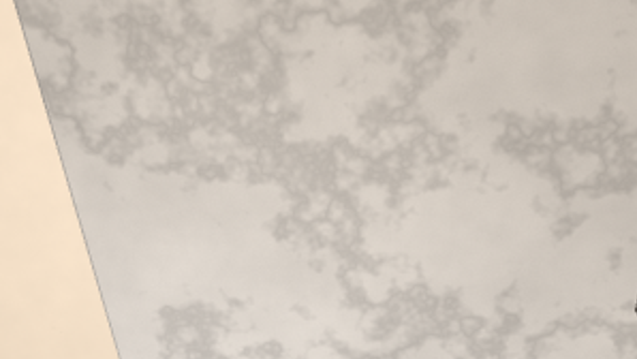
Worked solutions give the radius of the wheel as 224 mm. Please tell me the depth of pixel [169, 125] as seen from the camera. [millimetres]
386 mm
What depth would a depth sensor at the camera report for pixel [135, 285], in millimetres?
421 mm
